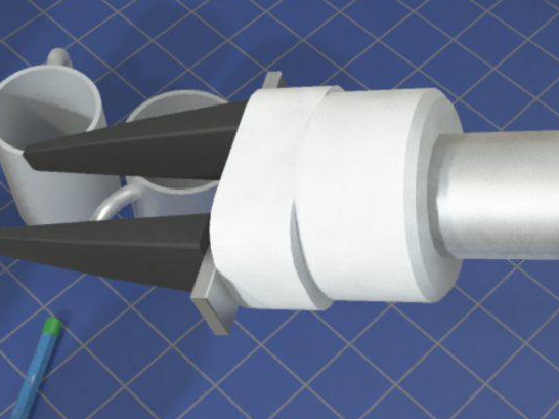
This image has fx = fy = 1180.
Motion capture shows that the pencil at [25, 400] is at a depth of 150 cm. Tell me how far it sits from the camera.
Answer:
150 cm
